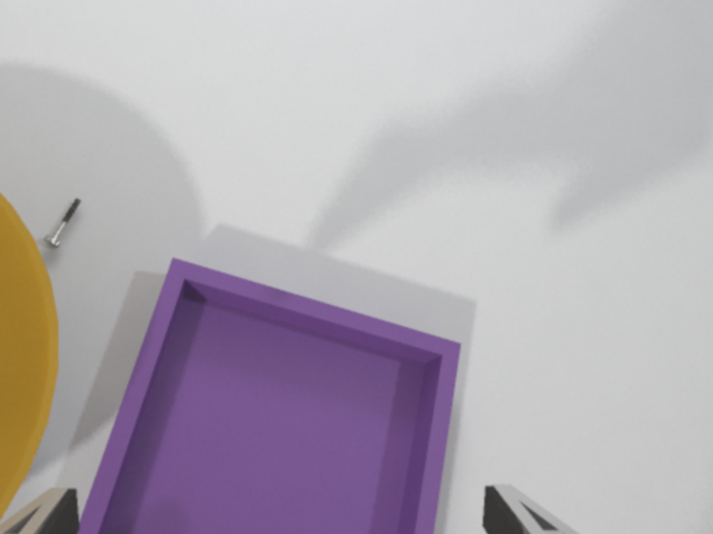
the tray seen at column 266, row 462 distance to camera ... 236 millimeters
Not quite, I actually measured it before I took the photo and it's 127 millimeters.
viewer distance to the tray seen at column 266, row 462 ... 127 millimeters
